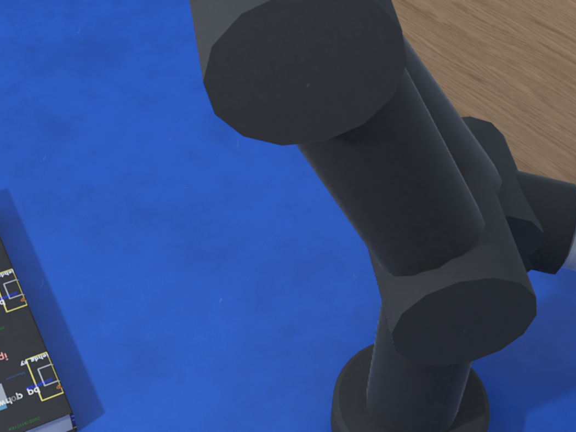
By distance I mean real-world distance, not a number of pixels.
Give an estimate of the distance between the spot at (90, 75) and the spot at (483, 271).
21.7 inches.
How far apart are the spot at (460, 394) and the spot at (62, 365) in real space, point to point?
11.8 inches.
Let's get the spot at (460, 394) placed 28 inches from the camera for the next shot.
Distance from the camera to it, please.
28.3 inches.
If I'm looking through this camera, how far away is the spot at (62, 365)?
32 inches.
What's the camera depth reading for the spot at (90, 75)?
40.2 inches.
